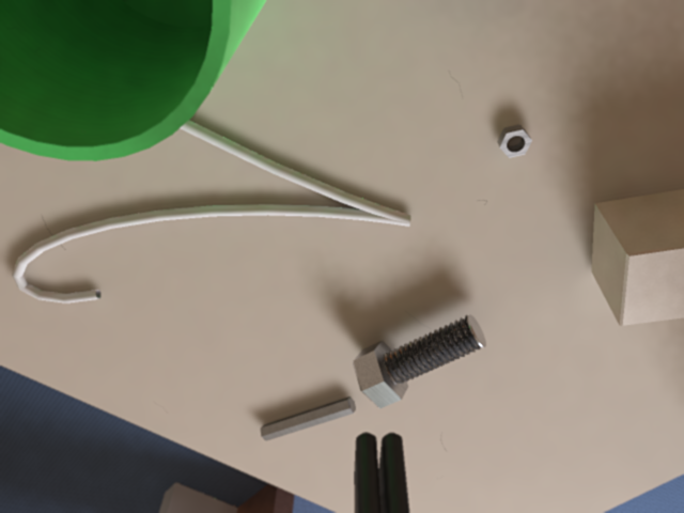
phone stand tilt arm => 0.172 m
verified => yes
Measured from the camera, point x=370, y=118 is 0.198 m away.
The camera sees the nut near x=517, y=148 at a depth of 0.2 m.
